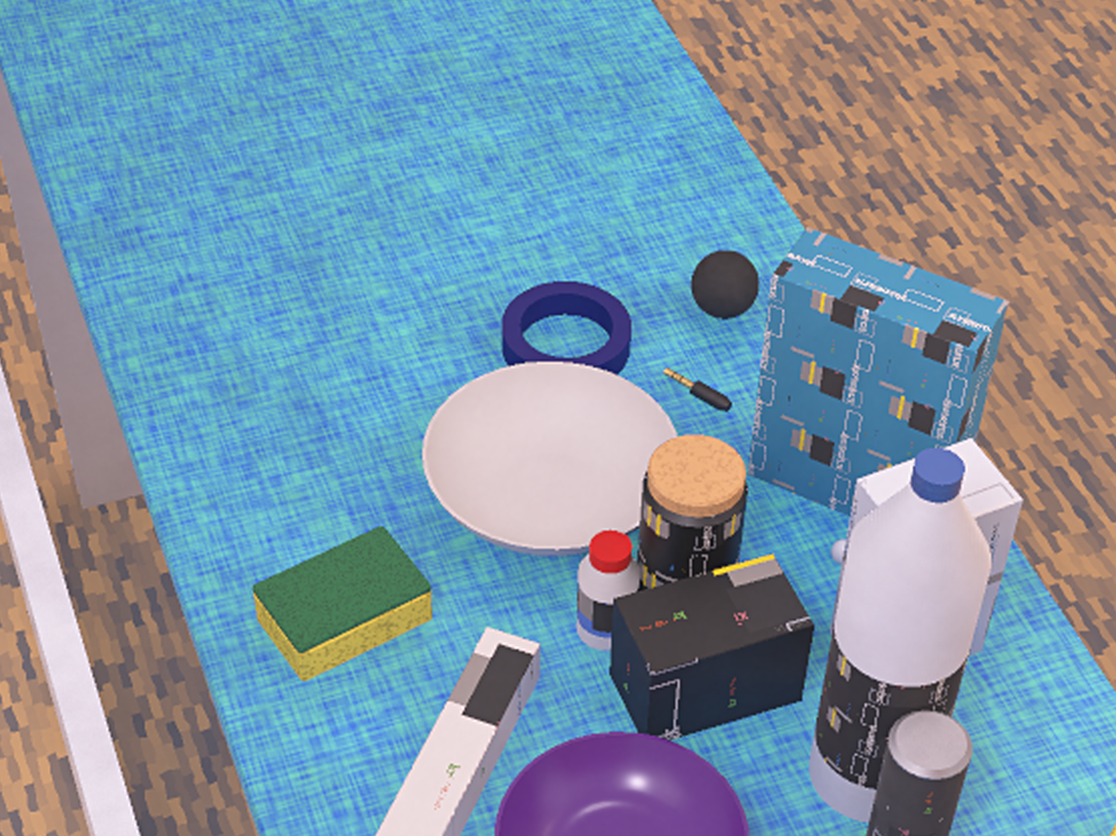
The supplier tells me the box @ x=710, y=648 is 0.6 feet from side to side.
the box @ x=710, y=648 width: 0.6 feet.
